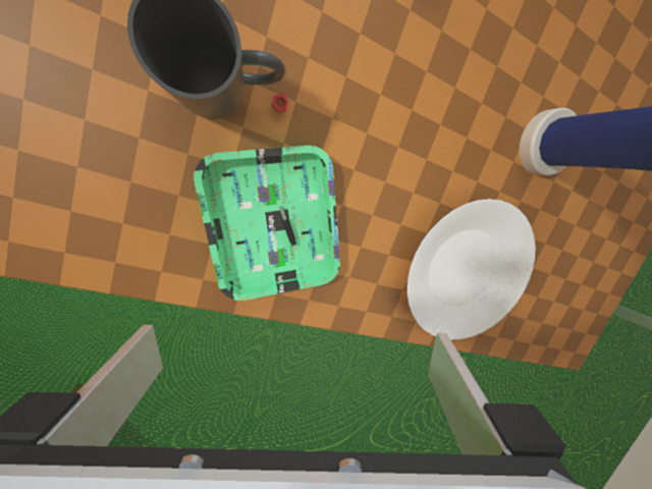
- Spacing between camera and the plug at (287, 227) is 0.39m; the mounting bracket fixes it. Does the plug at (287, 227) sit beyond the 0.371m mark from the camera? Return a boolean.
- True
